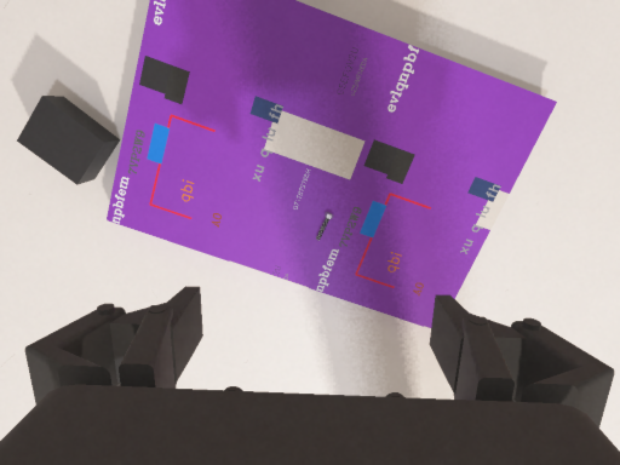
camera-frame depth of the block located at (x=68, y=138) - 23.2 cm
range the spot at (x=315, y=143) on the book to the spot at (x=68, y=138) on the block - 14.4 cm
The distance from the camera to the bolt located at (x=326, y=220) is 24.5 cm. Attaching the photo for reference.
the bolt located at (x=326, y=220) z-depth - 24.5 cm
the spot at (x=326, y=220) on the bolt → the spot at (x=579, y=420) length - 17.9 cm
